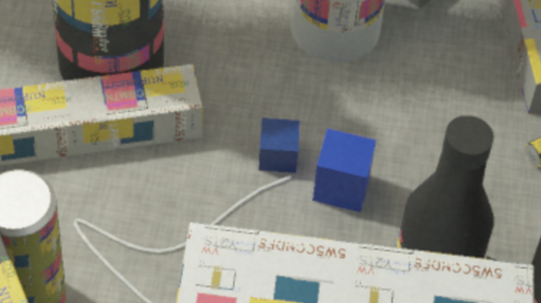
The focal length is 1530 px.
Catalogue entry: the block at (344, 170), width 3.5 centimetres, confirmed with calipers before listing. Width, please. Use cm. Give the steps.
Physical size ≈ 3.5 cm (your figure)
Answer: 3.5 cm
